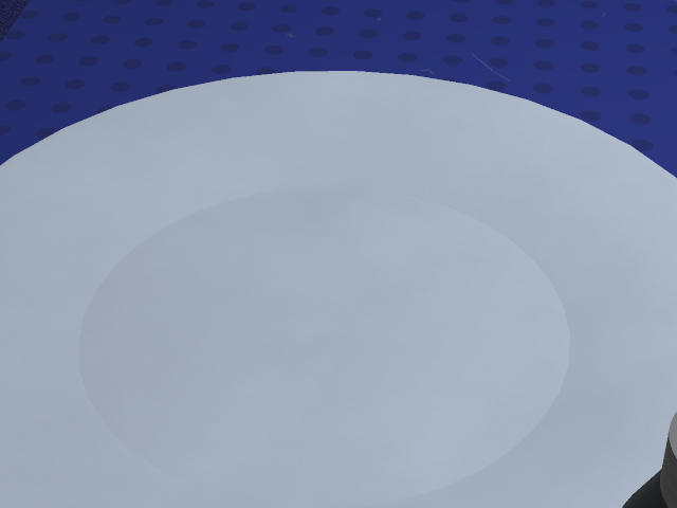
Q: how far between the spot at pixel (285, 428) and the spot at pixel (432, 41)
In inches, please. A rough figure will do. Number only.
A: 10
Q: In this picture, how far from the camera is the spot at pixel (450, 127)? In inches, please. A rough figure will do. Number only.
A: 20
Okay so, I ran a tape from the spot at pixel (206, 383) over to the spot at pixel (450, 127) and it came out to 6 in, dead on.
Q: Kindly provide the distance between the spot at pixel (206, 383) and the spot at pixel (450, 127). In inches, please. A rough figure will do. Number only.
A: 6
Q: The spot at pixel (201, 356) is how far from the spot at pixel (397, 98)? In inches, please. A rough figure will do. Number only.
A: 6
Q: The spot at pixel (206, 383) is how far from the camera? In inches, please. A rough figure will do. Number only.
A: 16
